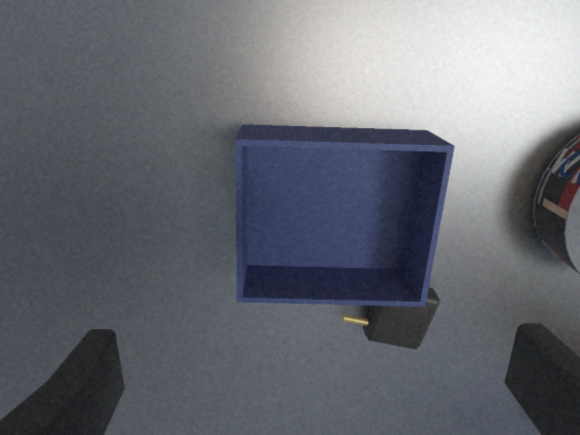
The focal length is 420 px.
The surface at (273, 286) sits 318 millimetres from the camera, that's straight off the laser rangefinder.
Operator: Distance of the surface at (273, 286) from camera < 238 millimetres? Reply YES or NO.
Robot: NO
